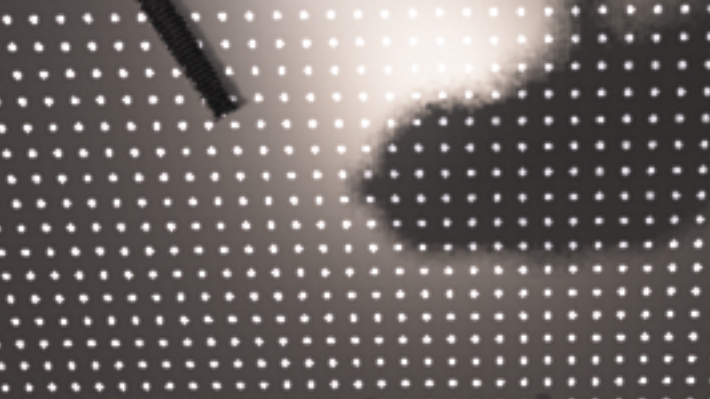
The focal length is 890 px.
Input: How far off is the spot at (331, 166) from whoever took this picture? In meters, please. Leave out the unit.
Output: 0.294
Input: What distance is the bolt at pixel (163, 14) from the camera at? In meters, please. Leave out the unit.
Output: 0.279
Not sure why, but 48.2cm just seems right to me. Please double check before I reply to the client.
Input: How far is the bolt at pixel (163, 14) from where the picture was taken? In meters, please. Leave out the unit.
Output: 0.279
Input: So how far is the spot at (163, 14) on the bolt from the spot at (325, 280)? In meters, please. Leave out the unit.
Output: 0.096
